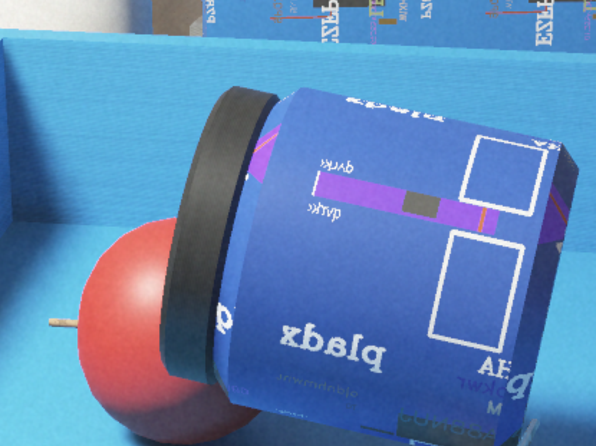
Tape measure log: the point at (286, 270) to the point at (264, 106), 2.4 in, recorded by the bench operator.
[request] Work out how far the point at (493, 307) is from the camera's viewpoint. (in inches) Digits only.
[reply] 27.5
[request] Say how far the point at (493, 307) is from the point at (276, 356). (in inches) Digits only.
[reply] 2.7
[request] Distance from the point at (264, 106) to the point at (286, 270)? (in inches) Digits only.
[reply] 2.4
